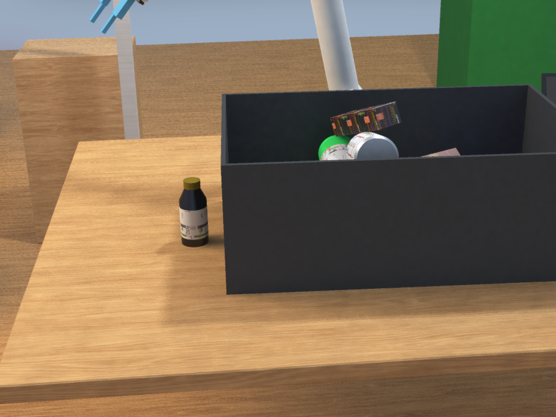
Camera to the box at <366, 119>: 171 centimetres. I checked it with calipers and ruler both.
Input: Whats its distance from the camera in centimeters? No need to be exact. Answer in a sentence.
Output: It's 171 centimetres, as stated.
